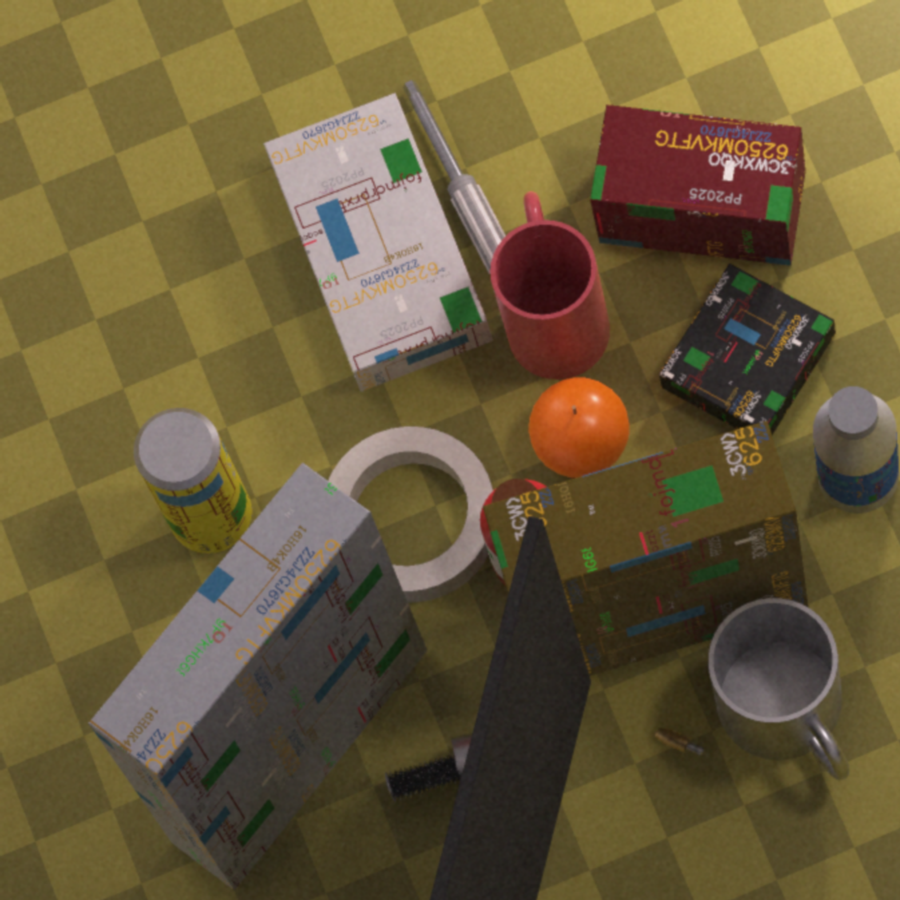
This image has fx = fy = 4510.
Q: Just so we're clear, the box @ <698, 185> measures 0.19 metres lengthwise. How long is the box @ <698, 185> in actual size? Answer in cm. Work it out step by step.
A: True size: about 19.0 cm (from the question)
No estimate is needed, so the answer is 19.0 cm.
